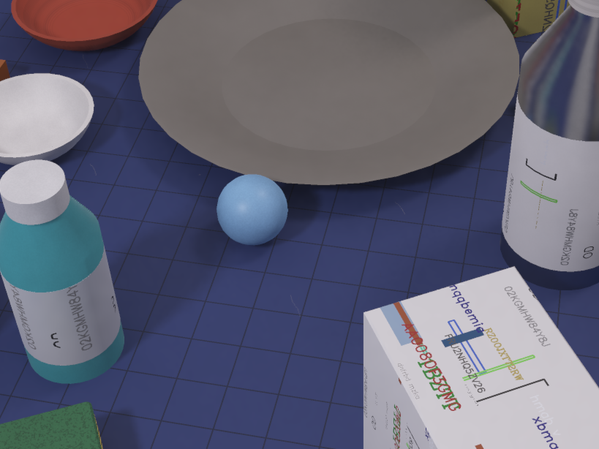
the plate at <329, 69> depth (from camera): 76.6 cm
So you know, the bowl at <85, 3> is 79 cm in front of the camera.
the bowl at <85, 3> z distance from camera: 79 cm
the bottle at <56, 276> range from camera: 51 cm
